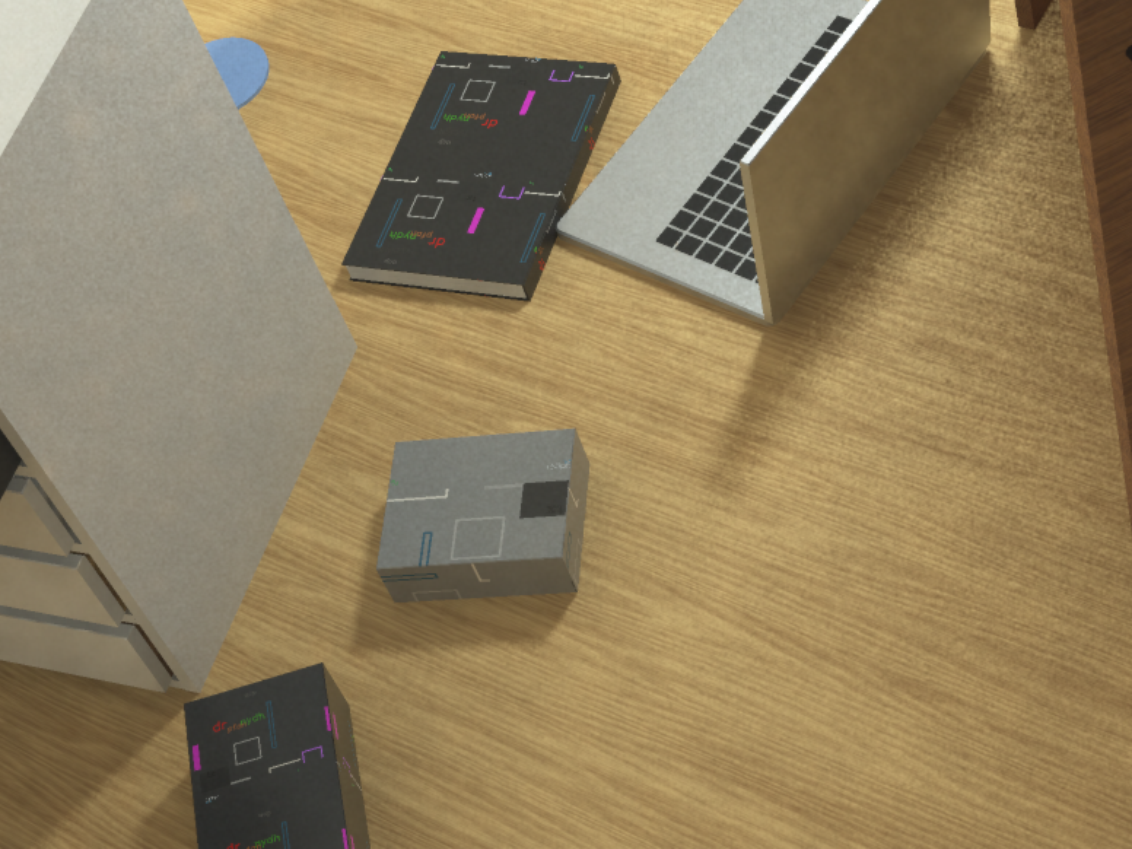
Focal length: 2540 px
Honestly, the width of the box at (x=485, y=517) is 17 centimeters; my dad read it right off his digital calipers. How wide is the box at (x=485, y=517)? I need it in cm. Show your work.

Actual size = 17.0 cm (as stated)
So the width is 17.0 cm.
